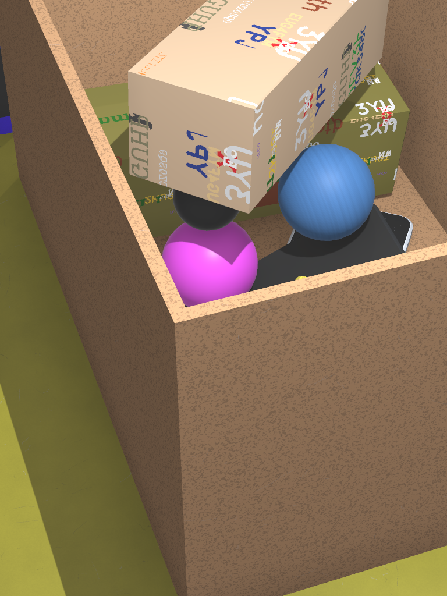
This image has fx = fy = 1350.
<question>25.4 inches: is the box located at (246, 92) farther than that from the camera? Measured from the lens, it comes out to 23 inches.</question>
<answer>no</answer>
